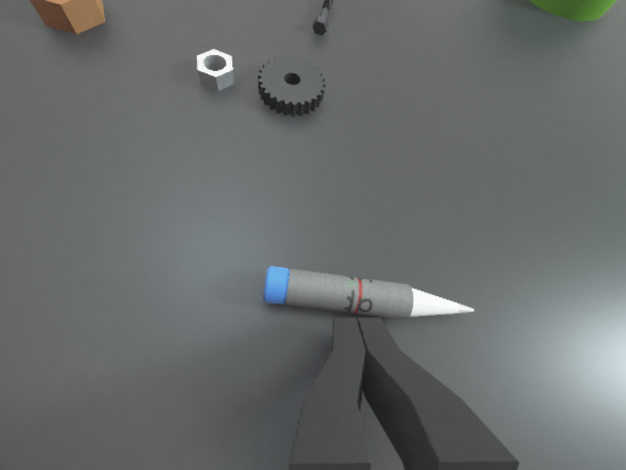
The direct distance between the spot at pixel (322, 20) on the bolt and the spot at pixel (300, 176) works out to 11.9 centimeters.
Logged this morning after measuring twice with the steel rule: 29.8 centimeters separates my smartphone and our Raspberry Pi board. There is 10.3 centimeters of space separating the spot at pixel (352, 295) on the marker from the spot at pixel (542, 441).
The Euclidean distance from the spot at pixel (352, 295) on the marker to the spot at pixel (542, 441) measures 10.3 centimeters.
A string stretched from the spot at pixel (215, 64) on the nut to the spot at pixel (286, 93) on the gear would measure 4.9 centimeters.
